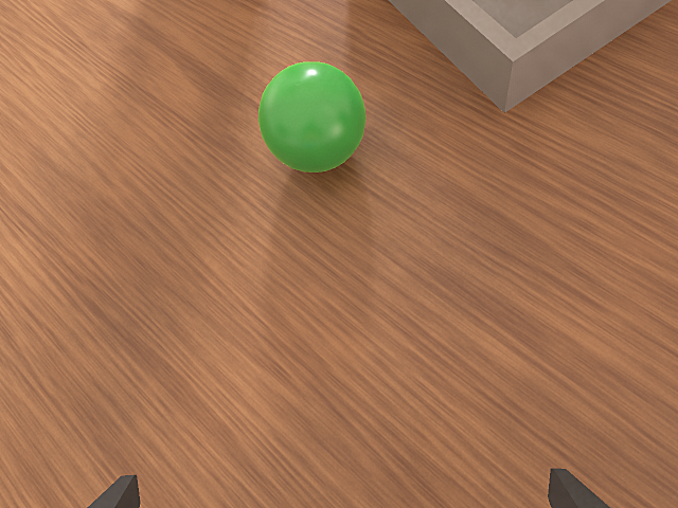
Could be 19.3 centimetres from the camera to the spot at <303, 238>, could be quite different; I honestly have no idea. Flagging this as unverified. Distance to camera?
22.2 centimetres
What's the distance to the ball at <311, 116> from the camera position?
19.4 centimetres
